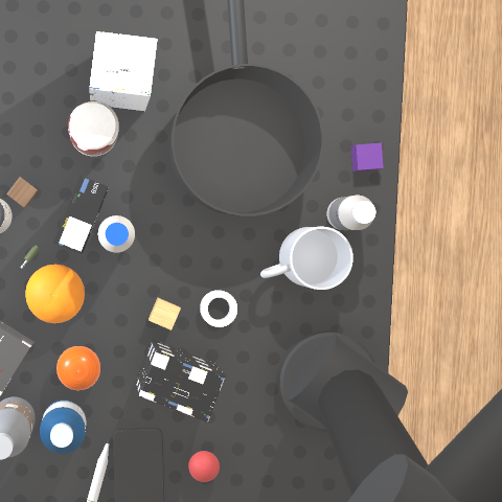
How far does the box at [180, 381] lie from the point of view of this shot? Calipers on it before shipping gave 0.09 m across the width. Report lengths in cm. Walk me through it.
True span = 9.0 cm (your figure)
Edge pixels: (142, 366), (218, 395)
Span in the image = √((218 − 142)² + (395 − 366)²) = 81 px
Focal length ≈ 1200 px
Distance = focal length × true span ÷ span in the image = 1200 × 9.0 ÷ 81 = 133.3 cm
